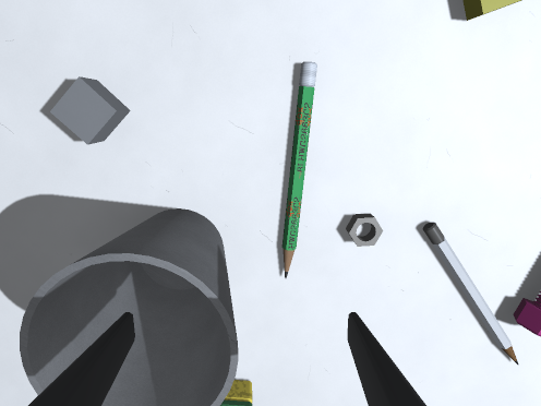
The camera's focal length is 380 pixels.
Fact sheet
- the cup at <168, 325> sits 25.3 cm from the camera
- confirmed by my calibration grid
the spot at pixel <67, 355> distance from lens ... 18.9 cm.
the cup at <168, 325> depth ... 25.3 cm.
